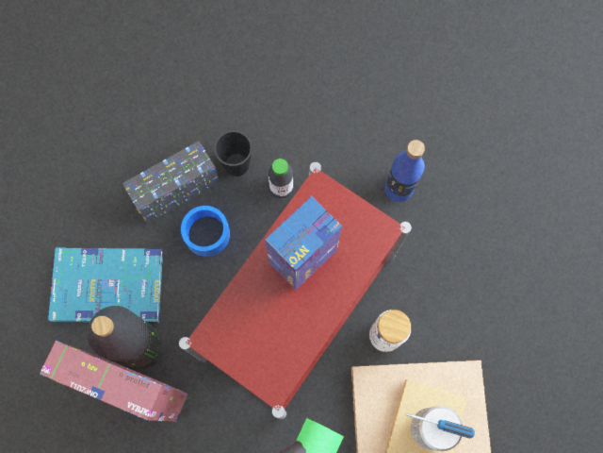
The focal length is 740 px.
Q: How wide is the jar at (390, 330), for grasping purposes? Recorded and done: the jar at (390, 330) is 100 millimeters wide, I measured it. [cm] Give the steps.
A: True size ≈ 10.0 cm (your figure)
There's nothing to calculate: the width is 10.0 cm.
